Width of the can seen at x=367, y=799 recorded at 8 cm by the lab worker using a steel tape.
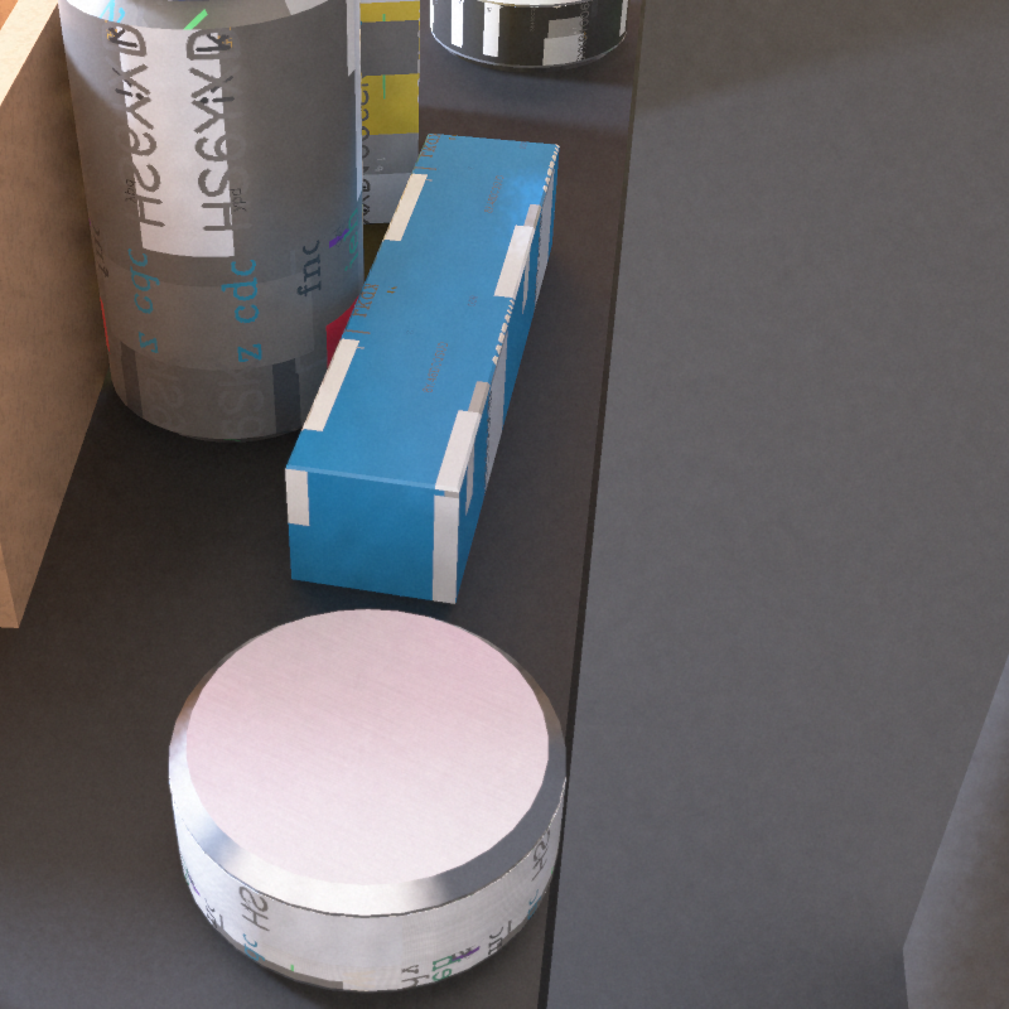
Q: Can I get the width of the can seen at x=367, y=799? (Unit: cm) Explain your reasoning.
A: Real span = 8.0 cm (your figure)
So the width is 8.0 cm.
